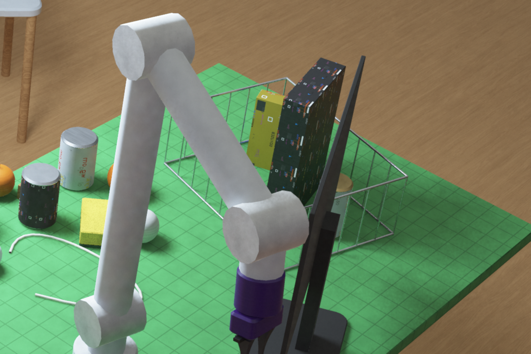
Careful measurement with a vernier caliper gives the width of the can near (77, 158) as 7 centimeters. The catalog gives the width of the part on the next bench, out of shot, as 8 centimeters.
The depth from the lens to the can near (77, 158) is 298 centimeters.
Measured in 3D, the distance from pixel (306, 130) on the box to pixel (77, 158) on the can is 43 centimeters.
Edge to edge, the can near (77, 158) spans 7 centimeters.
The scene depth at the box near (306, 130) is 290 centimeters.
